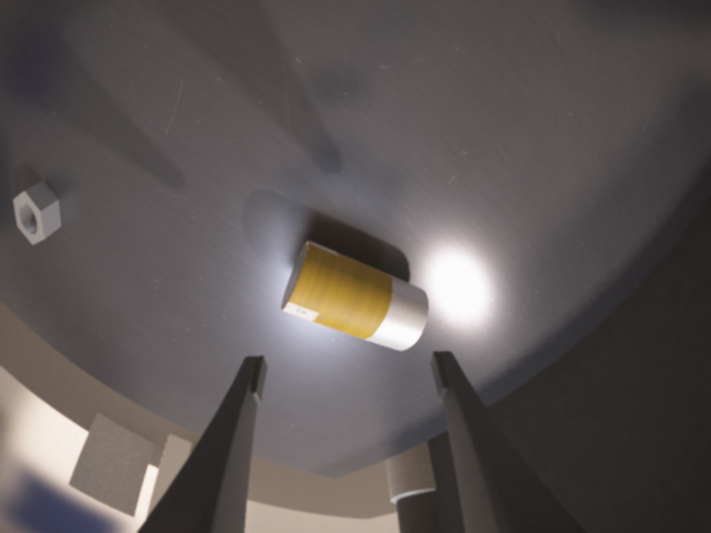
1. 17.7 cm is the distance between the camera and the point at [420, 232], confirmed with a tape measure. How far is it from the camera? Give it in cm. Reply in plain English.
The distance from the camera to the point at [420, 232] is 17.7 cm.
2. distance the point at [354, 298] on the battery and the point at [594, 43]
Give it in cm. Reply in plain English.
Measured point to point, the point at [354, 298] on the battery and the point at [594, 43] are 22 cm apart.
